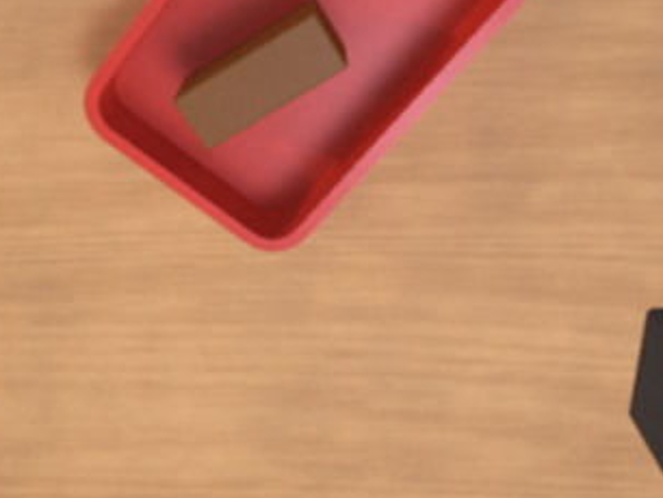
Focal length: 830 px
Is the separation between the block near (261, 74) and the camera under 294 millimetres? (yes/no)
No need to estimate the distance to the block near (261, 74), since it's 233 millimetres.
Yes.
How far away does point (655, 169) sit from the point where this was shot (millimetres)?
Approx. 279 millimetres.
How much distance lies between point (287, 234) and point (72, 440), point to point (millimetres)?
Approx. 135 millimetres.
